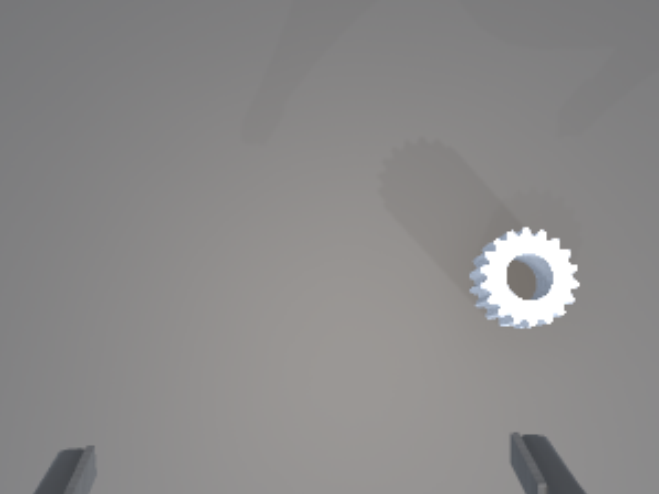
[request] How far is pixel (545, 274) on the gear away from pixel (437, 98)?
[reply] ~6.3 cm
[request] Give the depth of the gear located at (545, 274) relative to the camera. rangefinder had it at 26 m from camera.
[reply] 26 m can't be right. It looks like about 25.6 cm.
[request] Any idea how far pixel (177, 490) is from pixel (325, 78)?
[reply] ~13 cm
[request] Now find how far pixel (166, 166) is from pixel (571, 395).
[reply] ~13.8 cm
